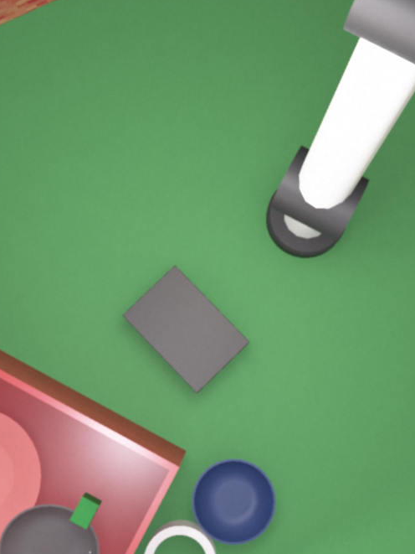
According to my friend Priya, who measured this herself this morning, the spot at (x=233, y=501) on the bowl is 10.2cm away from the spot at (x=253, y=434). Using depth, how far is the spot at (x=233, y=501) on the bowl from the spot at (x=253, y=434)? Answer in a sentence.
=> A straight line from the spot at (x=233, y=501) on the bowl to the spot at (x=253, y=434) would be 10.2cm long.
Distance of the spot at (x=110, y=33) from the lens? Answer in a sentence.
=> The z-distance from the camera to the spot at (x=110, y=33) is 126.7cm.
